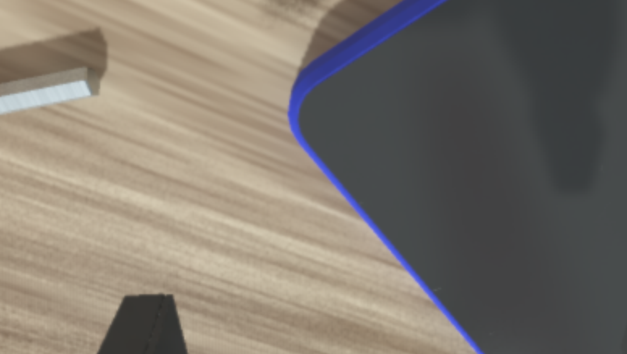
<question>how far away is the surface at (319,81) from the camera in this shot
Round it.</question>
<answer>~5in</answer>
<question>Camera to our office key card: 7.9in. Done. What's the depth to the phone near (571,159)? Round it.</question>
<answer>~5in</answer>
